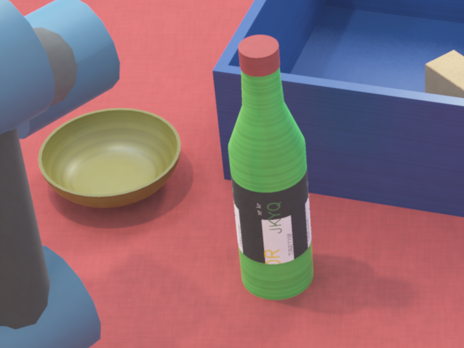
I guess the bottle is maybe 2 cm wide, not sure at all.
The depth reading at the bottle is 117 cm.
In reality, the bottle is 6 cm wide.
